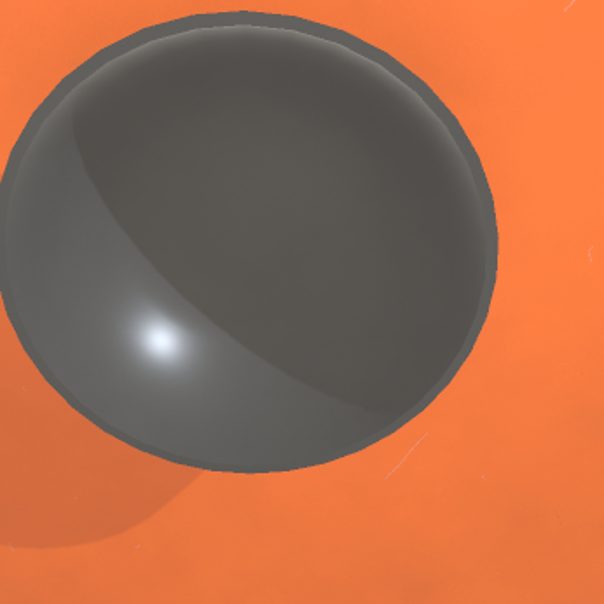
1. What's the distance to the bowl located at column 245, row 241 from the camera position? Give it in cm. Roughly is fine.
21
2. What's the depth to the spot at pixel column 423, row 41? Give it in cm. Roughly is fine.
19
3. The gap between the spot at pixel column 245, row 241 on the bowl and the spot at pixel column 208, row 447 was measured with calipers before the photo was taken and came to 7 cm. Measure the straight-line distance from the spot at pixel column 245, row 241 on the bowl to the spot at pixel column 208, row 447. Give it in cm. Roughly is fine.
7
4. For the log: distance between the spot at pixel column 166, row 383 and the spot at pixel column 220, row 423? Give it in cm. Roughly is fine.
2
